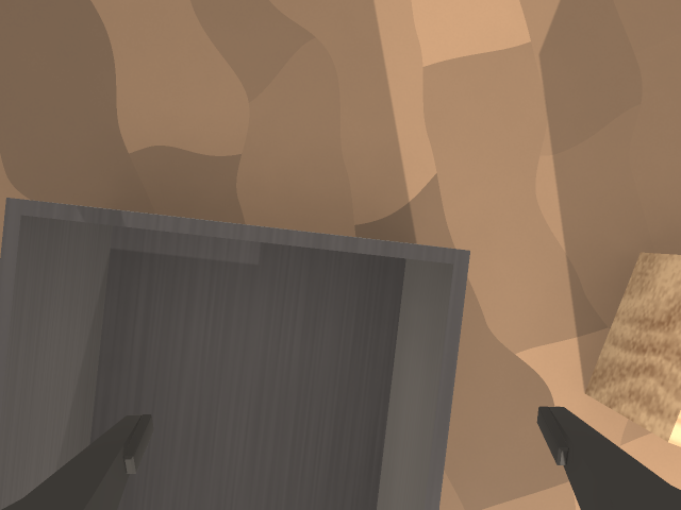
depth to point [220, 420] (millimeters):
229
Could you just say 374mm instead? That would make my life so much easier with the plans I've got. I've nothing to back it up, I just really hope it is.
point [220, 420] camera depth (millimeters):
229
